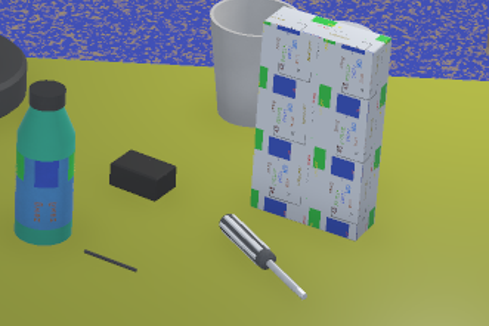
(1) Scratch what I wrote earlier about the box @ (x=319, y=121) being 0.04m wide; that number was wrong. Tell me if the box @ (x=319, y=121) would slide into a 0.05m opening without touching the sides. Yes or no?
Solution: No.
